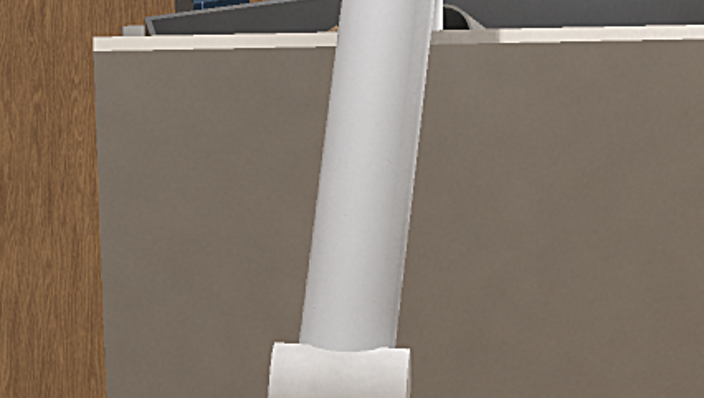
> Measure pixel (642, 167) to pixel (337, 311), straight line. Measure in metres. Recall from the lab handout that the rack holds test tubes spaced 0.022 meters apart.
Straight line: 0.46 meters.
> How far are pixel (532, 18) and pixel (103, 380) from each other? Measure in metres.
That's roughly 1.29 meters.
